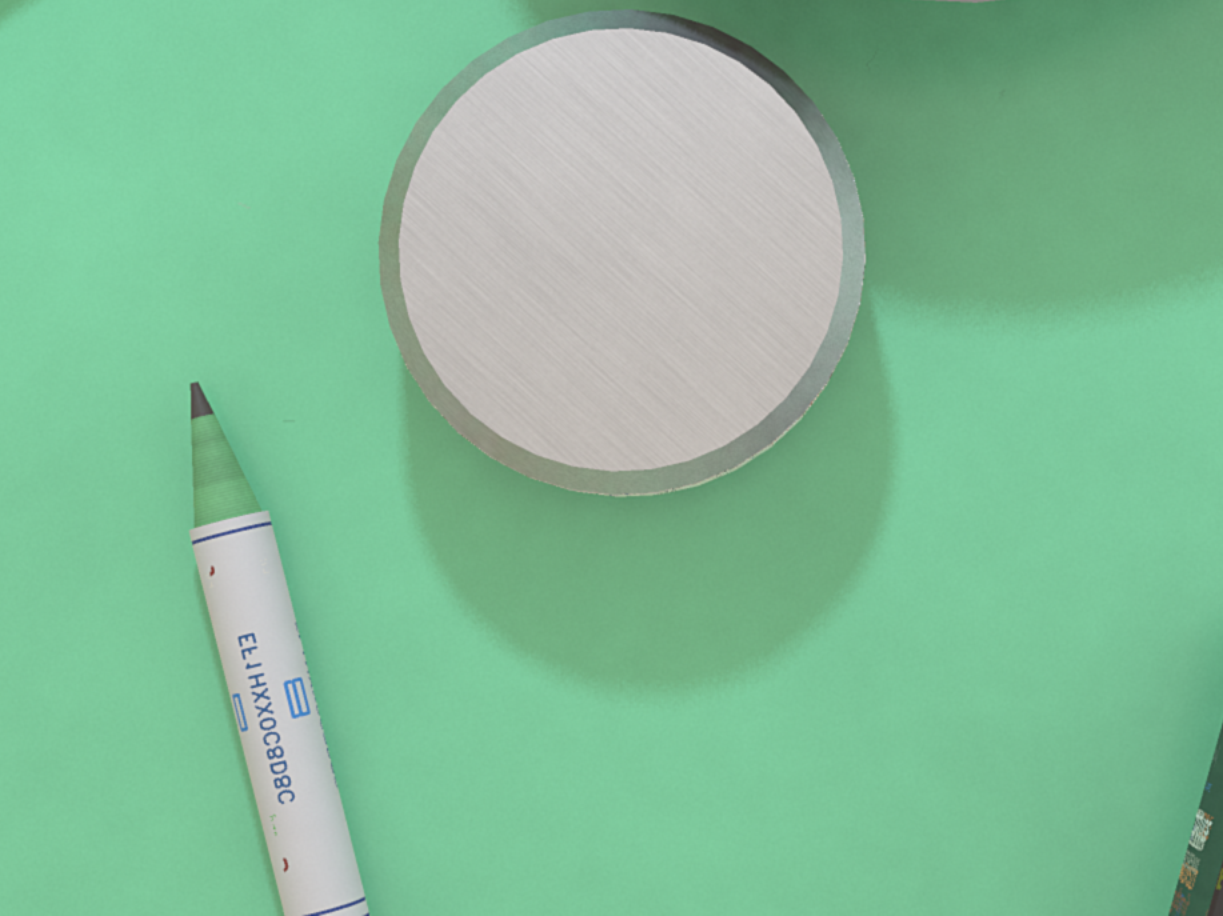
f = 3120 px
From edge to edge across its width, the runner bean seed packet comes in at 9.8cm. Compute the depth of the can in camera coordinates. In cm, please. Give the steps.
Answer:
Real span ≈ 8.4 cm
Edge pixels: (406, 144), (838, 360)
Span in the image = √((838 − 406)² + (360 − 144)²) = 483 px
Depth = focal length × real span ÷ span in the image = 3120 × 8.4 ÷ 483 = 54.3 cm
